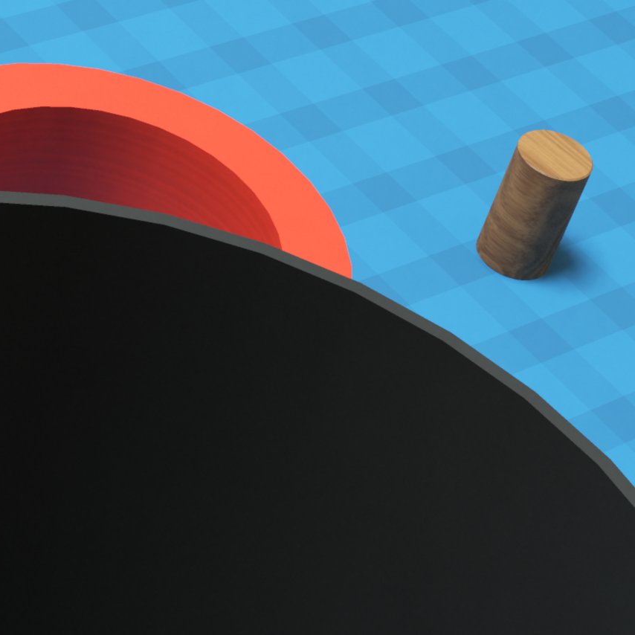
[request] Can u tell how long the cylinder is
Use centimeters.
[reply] 3.6
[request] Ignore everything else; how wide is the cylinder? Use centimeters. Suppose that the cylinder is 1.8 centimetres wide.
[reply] 1.8
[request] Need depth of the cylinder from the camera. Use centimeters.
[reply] 65.9
